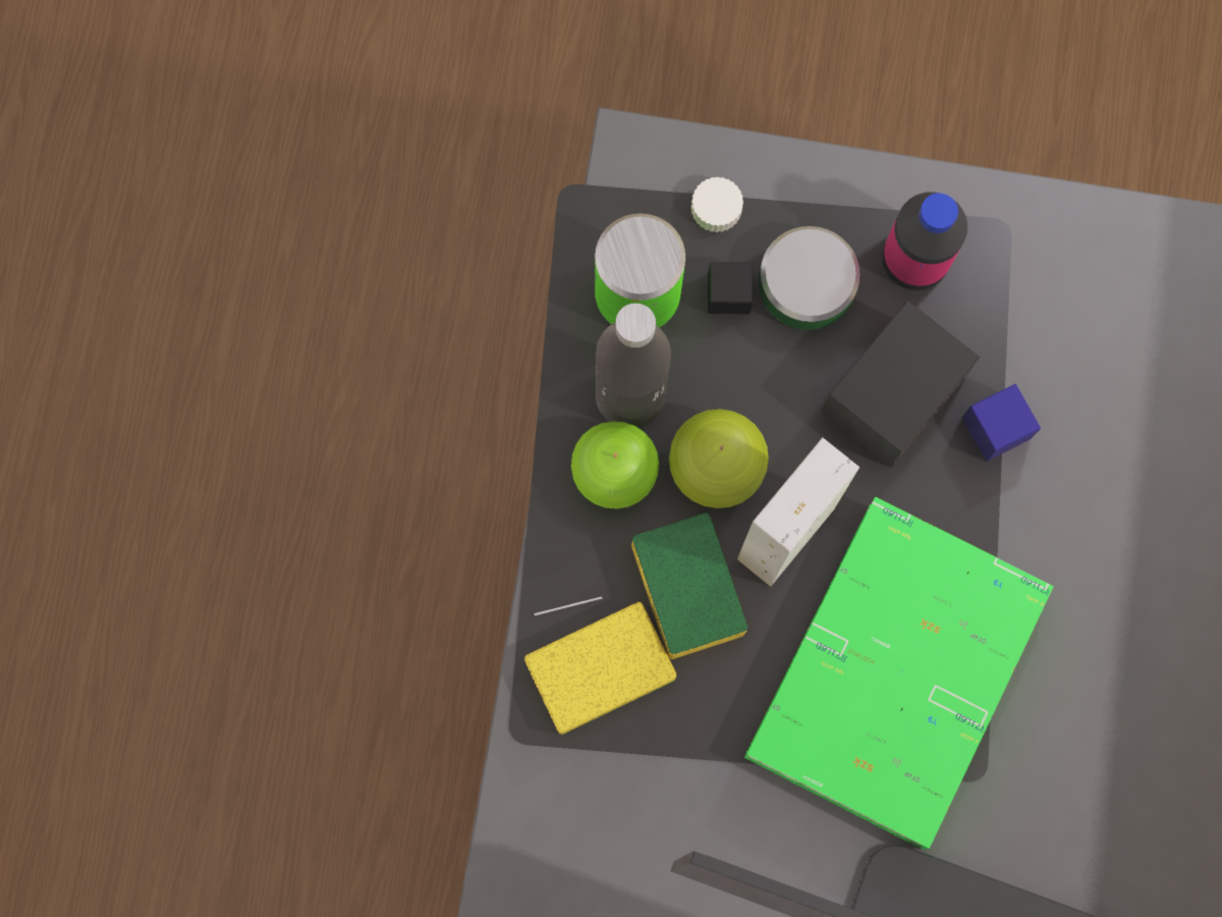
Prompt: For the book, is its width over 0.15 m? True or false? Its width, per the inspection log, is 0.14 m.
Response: False.

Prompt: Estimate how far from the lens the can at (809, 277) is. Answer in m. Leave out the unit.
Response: 1.53

